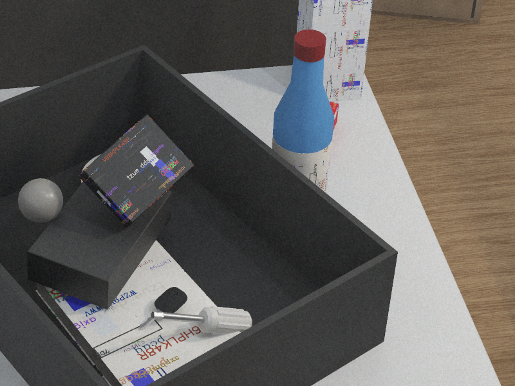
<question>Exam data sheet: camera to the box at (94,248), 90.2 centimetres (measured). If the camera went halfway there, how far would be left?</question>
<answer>Going by the figure you gave, it's 45.1 centimetres.</answer>
